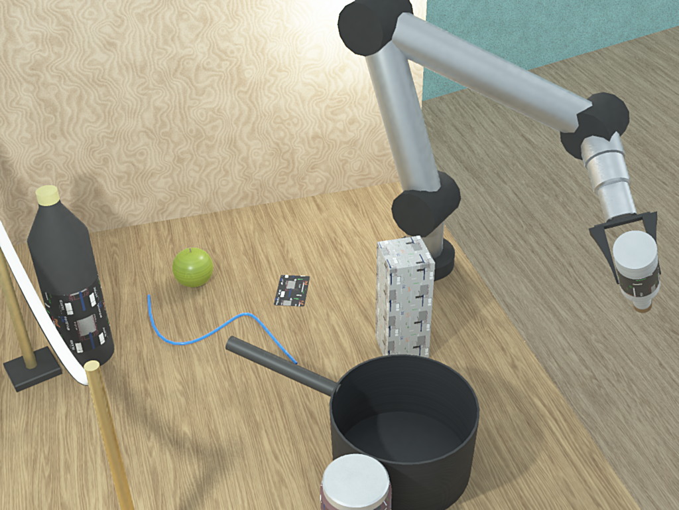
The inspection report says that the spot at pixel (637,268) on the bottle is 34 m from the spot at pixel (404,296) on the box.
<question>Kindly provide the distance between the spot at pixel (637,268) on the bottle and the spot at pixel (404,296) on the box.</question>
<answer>That 34 m doesn't fit this picture. I'd estimate 33.7 centimeters.</answer>
